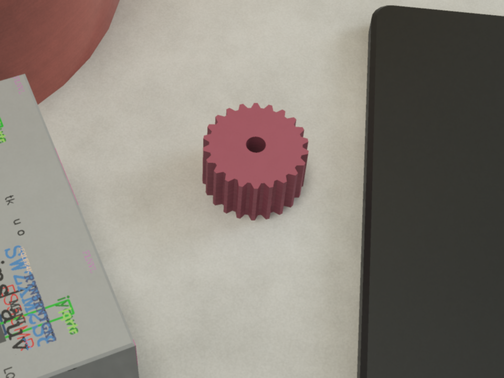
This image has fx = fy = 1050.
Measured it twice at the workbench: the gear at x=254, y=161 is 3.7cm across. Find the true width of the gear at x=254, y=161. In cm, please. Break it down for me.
Physical size ≈ 3.7 cm (as stated)
Answer: 3.7 cm
